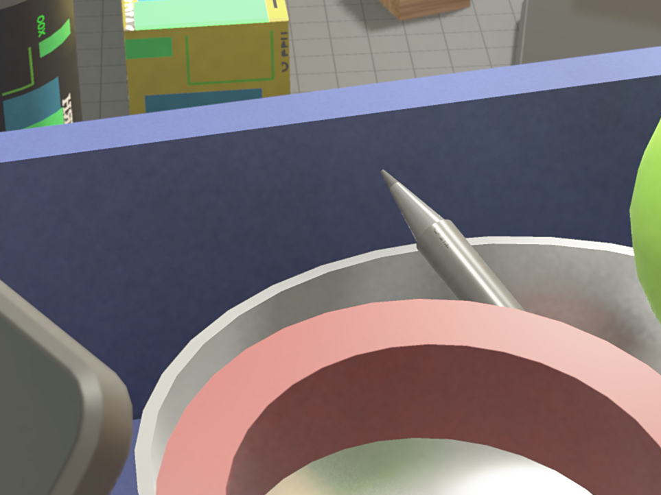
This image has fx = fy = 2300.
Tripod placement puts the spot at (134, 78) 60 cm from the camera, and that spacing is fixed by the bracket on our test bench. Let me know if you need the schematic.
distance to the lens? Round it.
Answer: 60 cm
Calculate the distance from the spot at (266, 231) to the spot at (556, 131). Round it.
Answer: about 7 cm
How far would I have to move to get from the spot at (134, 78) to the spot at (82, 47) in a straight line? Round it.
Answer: about 7 cm
